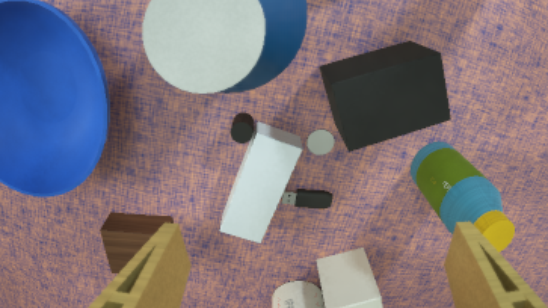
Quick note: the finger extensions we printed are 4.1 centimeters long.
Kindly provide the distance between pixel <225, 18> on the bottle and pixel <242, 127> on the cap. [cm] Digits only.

19.7

